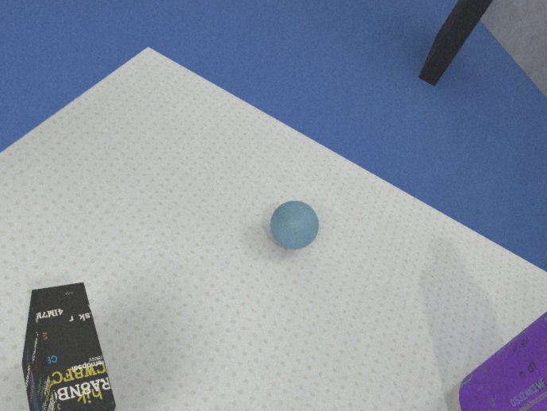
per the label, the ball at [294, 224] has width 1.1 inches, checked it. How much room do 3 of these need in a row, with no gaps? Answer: 3.3 inches
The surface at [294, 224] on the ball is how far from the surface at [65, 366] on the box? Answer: ~6.5 inches
